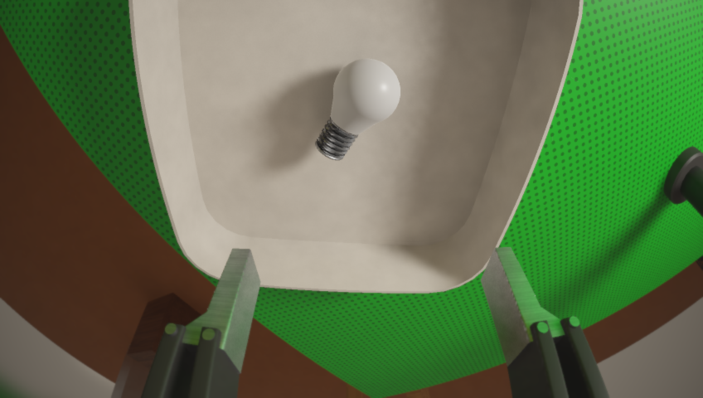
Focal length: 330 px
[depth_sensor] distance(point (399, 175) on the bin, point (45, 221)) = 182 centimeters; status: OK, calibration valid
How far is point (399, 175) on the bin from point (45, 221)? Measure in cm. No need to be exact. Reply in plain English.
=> 182 centimeters, as you mentioned.
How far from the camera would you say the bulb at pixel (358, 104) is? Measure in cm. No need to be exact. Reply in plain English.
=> 17 centimeters.
